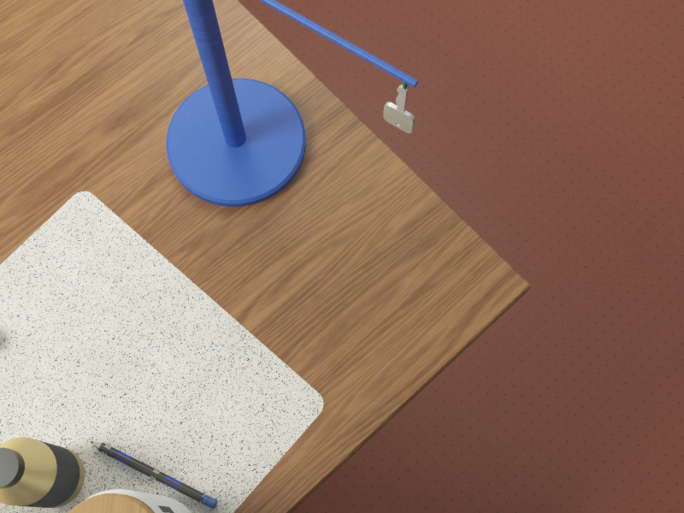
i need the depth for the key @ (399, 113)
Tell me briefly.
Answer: Around 569 mm.
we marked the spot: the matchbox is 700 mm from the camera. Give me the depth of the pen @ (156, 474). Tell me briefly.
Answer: Looks like 725 mm.
